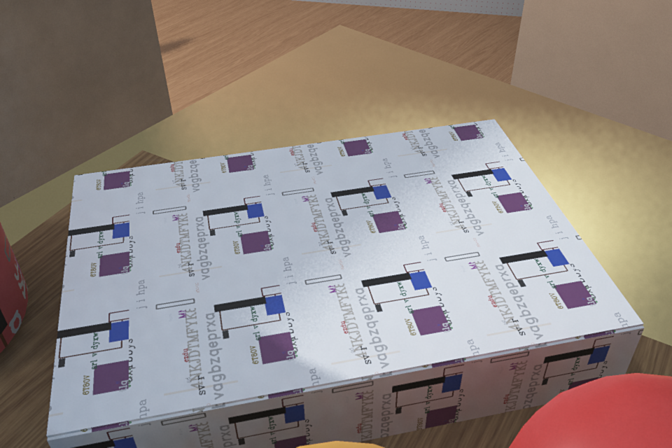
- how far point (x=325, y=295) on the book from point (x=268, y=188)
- 6.6 cm
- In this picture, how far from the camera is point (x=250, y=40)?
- 250.2 cm
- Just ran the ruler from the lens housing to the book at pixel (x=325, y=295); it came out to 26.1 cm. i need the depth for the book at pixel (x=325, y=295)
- 26.1 cm
